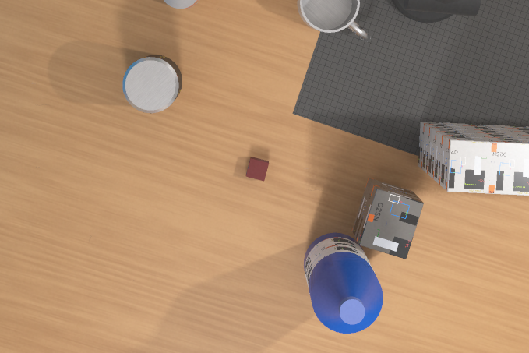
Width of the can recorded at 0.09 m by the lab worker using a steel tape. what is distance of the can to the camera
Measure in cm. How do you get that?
Actual size = 9.0 cm (your figure)
Endpoints: (131, 104), (173, 62)
Apparent size = √((173 − 131)² + (104 − 62)²) = 59 px
Focal length ≈ 1370 px
Depth = focal length × actual size / apparent size = 1370 × 9.0 / 59 = 209.0 cm
